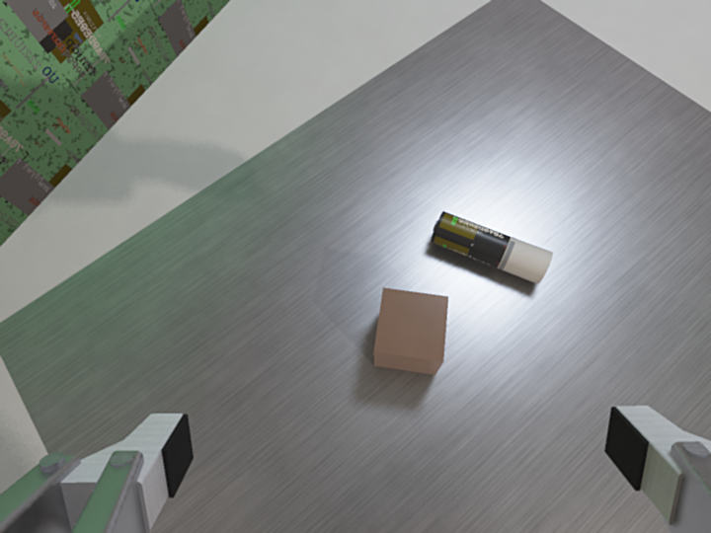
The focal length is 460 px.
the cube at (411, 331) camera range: 23.9 cm
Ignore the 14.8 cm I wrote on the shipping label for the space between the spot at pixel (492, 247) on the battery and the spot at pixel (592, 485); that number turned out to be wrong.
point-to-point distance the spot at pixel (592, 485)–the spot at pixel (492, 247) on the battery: 13.6 cm
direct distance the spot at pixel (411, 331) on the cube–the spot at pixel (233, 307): 11.6 cm
